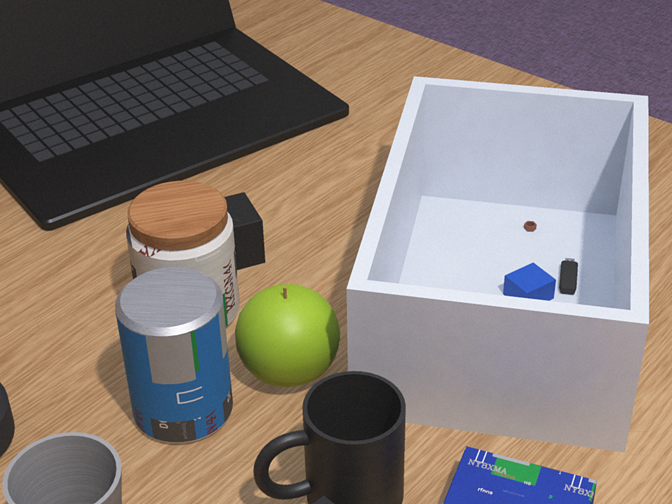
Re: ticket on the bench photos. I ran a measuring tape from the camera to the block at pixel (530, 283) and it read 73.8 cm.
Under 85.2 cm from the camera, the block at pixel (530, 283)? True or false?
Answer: true
